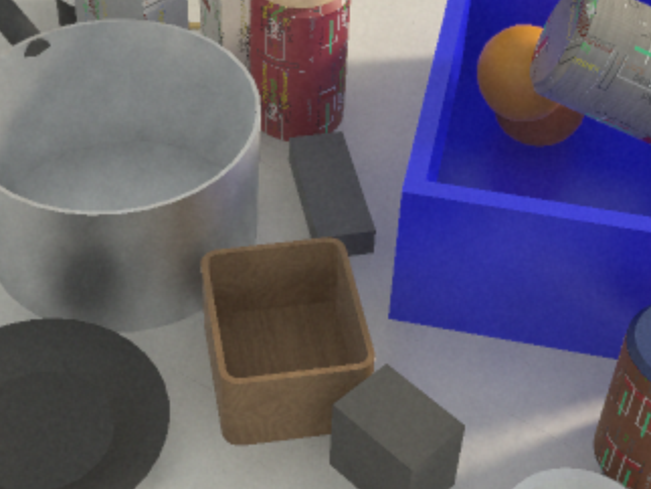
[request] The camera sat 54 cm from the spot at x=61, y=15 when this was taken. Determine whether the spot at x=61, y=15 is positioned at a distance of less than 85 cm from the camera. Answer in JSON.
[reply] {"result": true}
